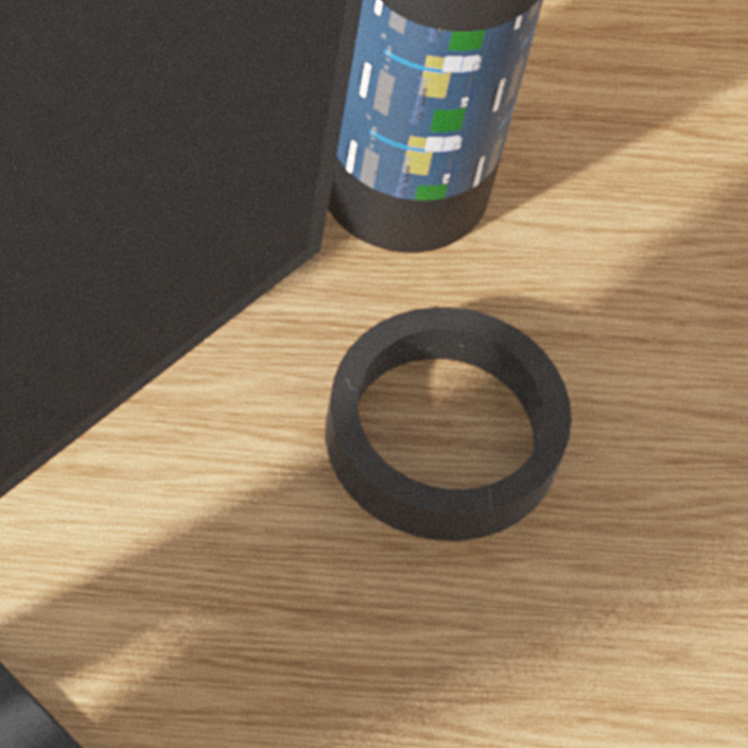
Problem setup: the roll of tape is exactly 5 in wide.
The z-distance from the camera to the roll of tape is 51 in.
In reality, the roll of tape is 5 in wide.
